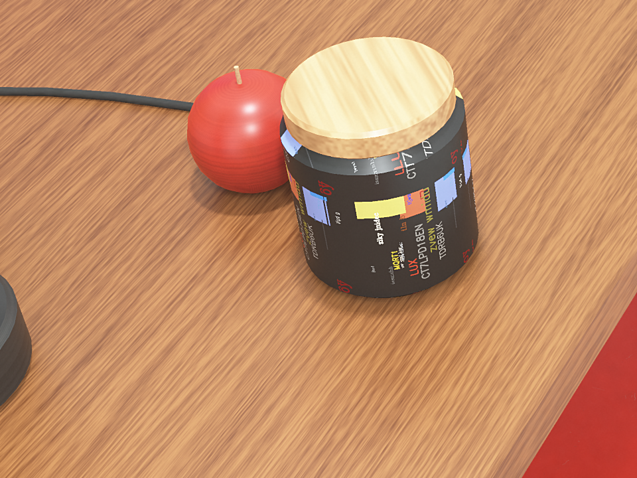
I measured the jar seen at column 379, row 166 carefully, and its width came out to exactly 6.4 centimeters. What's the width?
6.4 centimeters
